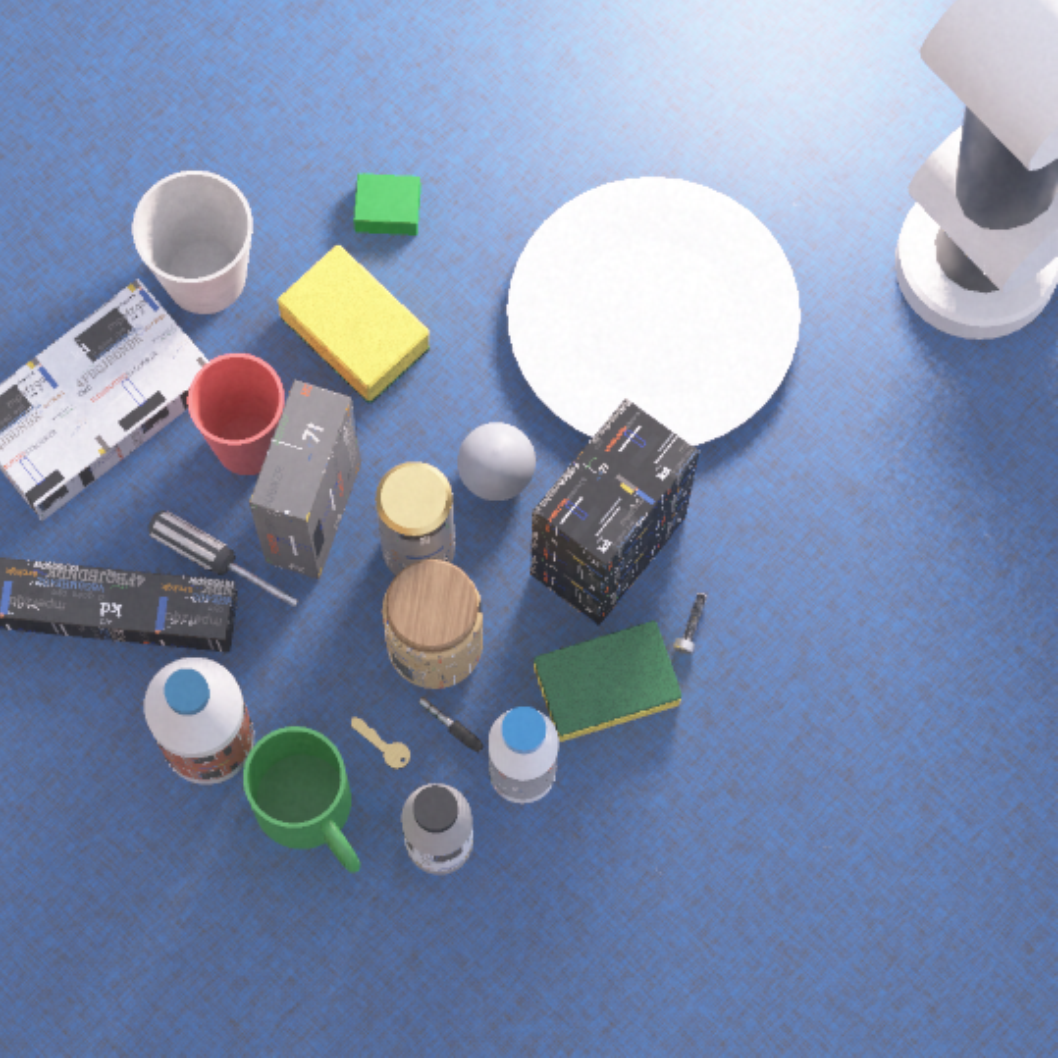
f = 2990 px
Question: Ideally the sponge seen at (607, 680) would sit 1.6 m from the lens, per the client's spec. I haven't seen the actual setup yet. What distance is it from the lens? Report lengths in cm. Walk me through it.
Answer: Physical size ≈ 6.3 cm
Edge pixels: (594, 638), (620, 722)
Apparent size = √((620 - 594)² + (722 - 638)²) = 88 px
Depth = focal length × physical size / apparent size = 2990 × 6.3 / 88 = 214.1 cm
